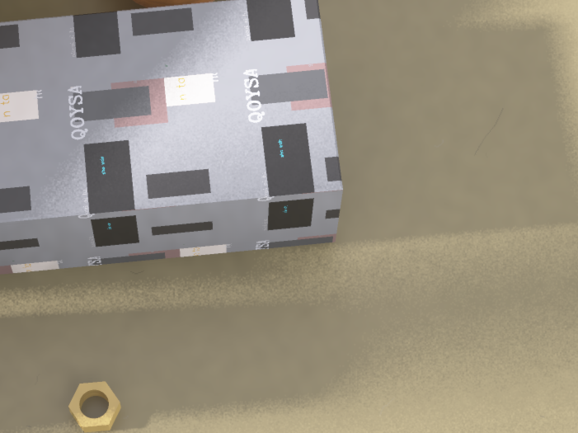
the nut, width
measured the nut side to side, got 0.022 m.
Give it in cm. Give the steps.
Physical size = 2.2 cm (from the question)
Answer: 2.2 cm
